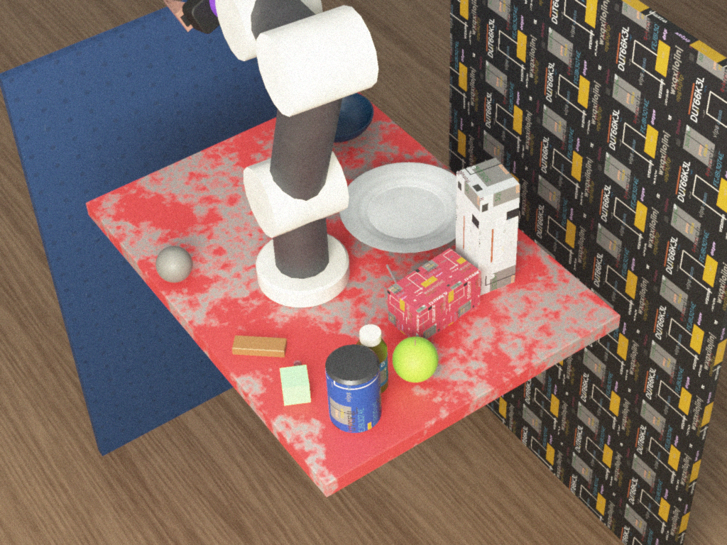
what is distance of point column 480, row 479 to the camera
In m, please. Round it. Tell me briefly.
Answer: That's 3.1 m.
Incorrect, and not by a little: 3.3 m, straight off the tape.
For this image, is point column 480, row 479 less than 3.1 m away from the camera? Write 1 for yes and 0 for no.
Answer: 0
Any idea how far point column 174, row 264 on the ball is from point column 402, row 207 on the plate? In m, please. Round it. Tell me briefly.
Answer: It comes to 0.4 m.
